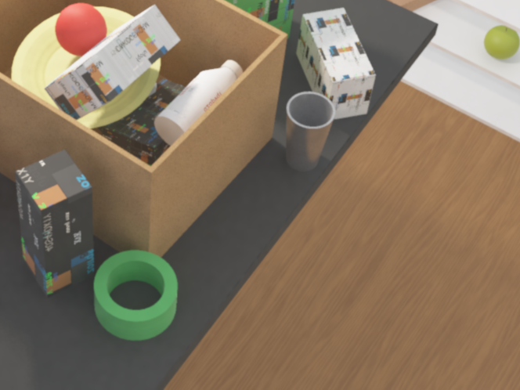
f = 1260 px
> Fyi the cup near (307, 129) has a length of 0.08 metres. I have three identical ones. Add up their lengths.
0.24 metres.
